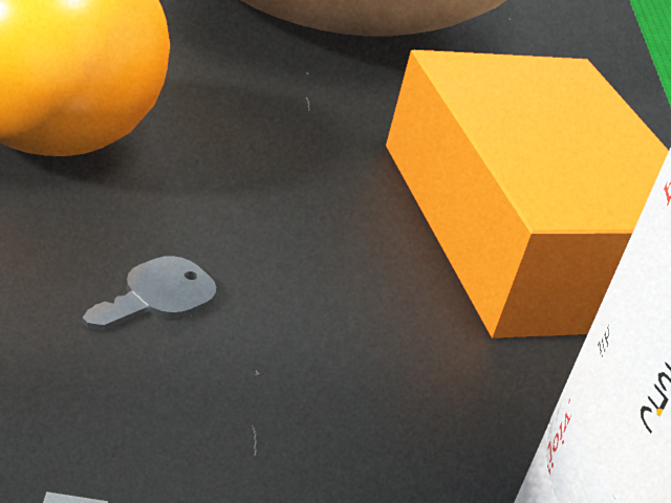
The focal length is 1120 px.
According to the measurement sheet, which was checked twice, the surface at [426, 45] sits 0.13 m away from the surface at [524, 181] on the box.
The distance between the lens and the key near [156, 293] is 0.24 m.
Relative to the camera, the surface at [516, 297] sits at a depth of 0.24 m.
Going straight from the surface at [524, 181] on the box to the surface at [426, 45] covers 0.13 m.
